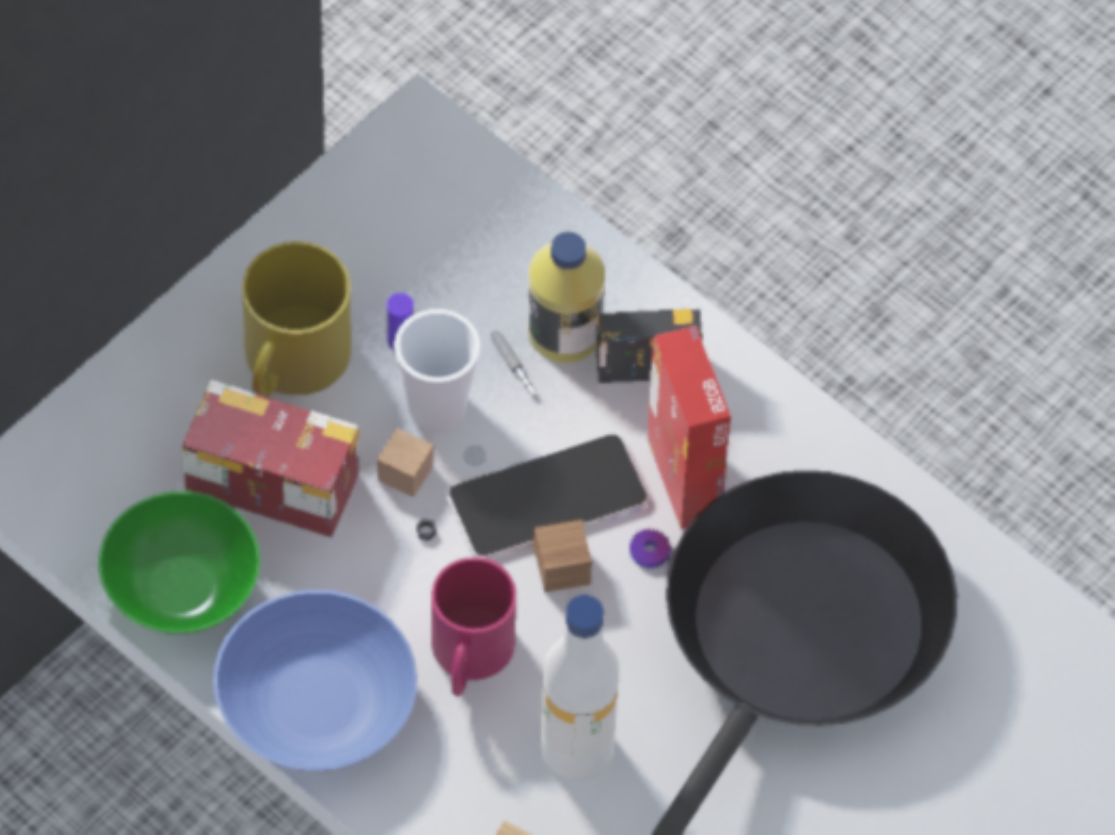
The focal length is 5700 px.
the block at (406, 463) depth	15.6 feet
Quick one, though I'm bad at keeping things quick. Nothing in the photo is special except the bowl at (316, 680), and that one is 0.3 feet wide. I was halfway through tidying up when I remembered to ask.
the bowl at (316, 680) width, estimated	0.3 feet
